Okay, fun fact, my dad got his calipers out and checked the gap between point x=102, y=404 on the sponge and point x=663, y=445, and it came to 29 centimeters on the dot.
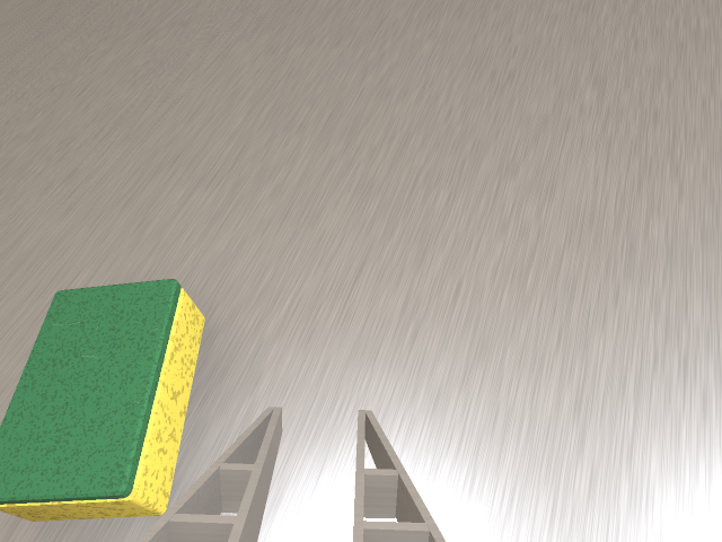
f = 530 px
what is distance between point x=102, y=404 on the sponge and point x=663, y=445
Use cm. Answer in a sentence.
As the crow flies, point x=102, y=404 on the sponge to point x=663, y=445 is 29 centimeters.
